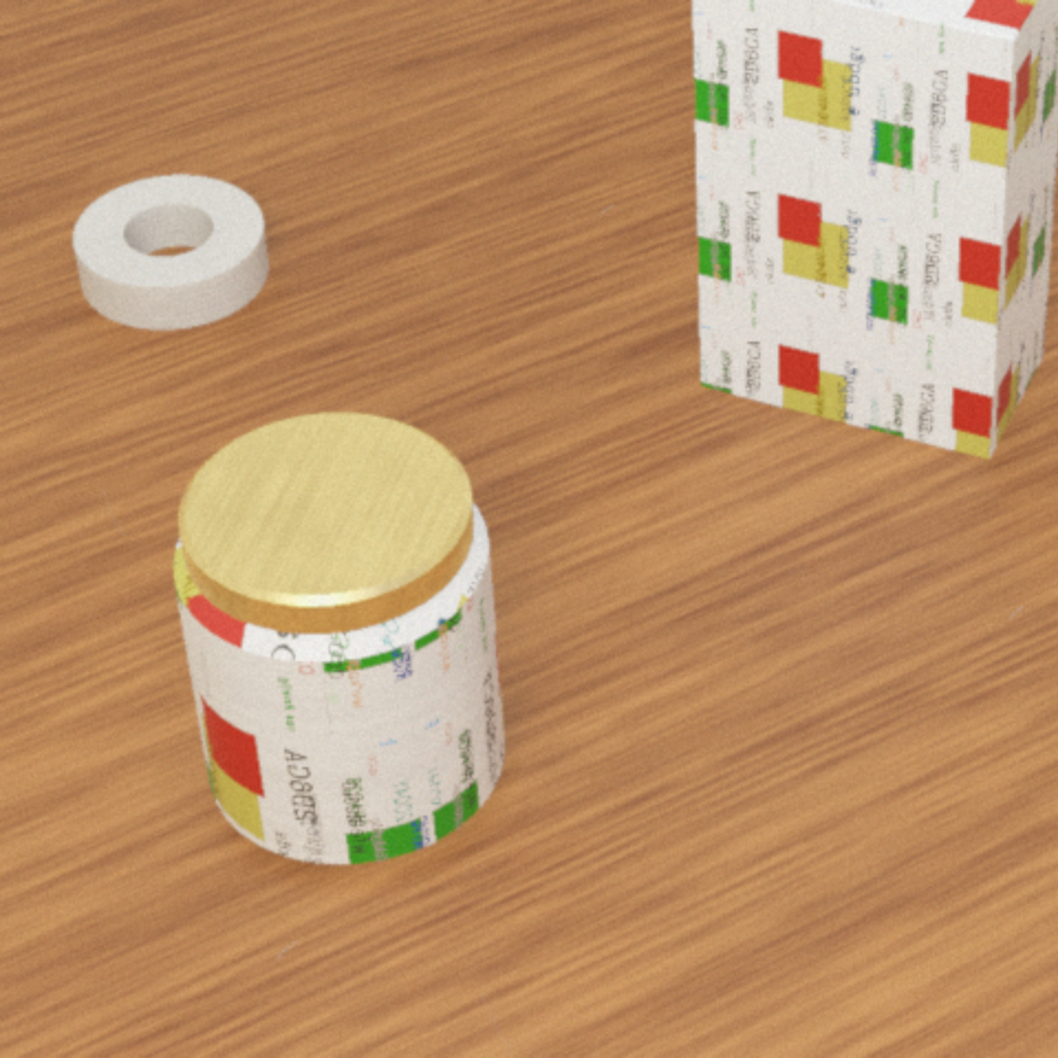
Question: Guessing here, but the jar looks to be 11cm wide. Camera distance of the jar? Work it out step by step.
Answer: True size ≈ 8.6 cm
Edge pixels: (190, 663), (493, 613)
Size in the image = √((493 - 190)² + (663 - 613)²) = 307 px
Focal length ≈ 3200 px
Depth = focal length · true size / size in the image = 3200 · 8.6 / 307 = 89.6 cm
